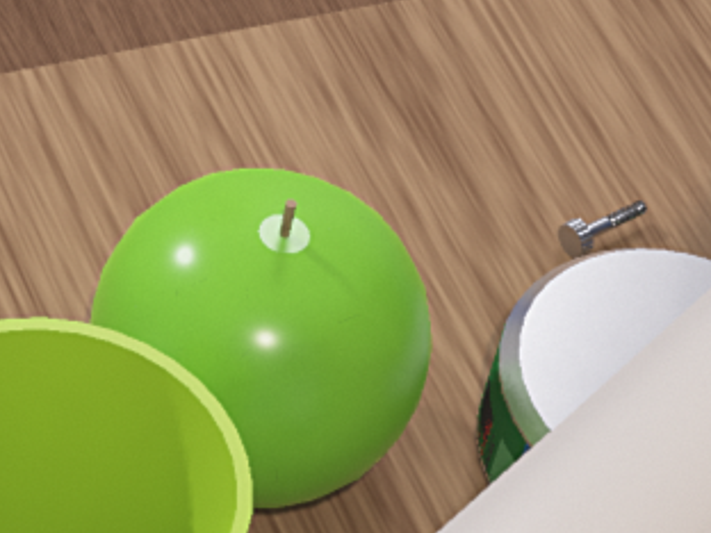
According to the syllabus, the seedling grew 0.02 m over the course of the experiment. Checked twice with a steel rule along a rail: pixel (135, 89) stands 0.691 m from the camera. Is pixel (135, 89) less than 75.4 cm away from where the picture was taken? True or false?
True.

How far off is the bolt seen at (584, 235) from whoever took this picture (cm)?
67.4 cm.

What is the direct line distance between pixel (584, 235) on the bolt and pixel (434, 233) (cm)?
3.5 cm.

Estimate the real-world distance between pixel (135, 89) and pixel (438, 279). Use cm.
8.7 cm.

